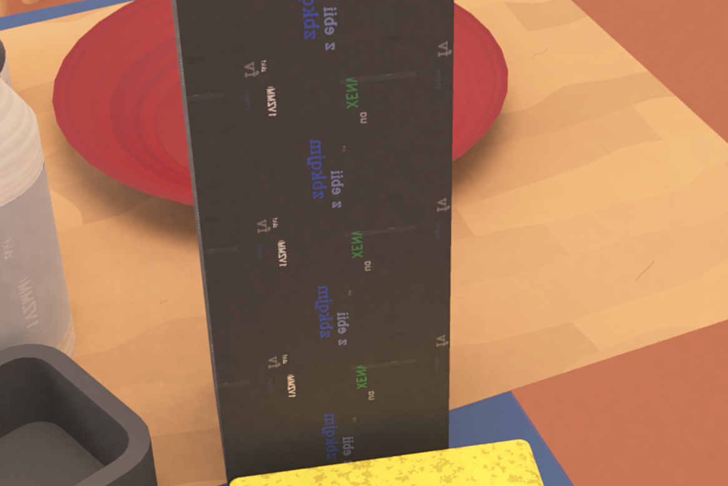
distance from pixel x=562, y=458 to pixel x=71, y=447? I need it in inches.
48.9
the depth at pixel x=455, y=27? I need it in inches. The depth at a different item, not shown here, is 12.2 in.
29.8
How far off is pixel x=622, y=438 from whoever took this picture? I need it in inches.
70.2
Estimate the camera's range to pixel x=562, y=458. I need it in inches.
69.3
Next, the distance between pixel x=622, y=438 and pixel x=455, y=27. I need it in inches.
43.3
